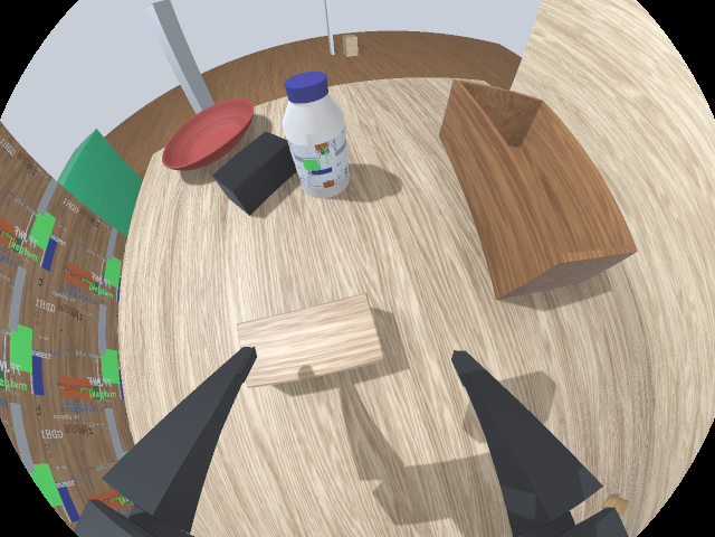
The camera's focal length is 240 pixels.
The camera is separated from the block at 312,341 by 0.14 m.
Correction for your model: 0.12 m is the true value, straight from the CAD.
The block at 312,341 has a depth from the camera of 0.12 m.
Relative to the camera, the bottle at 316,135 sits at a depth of 0.133 m.
